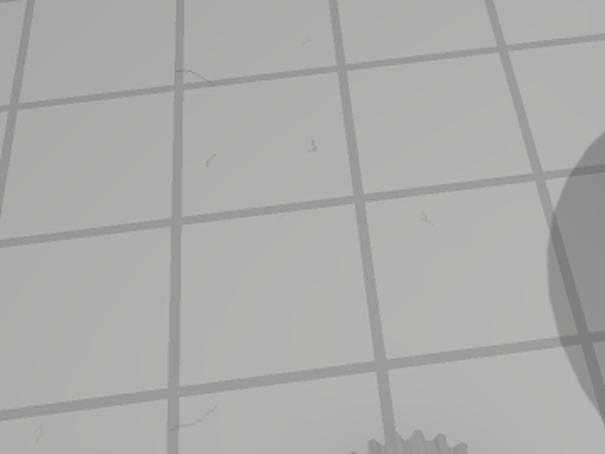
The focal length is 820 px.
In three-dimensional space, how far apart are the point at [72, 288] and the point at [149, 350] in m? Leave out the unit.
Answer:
0.017
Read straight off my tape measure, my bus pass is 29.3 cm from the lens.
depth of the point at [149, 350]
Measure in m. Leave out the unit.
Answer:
0.121
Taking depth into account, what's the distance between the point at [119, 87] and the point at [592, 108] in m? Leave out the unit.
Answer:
0.083
